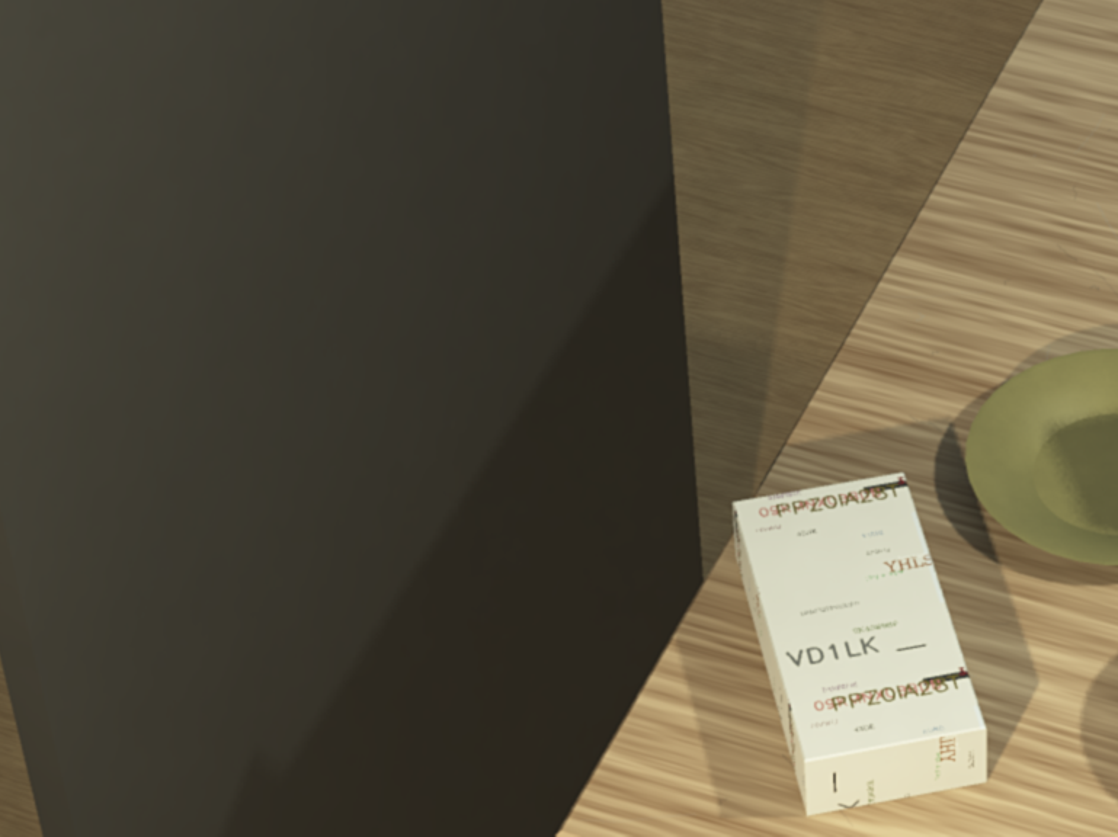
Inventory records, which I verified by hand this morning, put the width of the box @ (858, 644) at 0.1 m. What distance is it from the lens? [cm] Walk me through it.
True size ≈ 10.0 cm (as stated)
Edges: (766, 667), (948, 617)
Size in the image = √((948 − 766)² + (667 − 617)²) = 189 px
Focal length ≈ 4240 px
Depth = focal length × true size ÷ size in the image = 4240 × 10.0 ÷ 189 = 224.3 cm
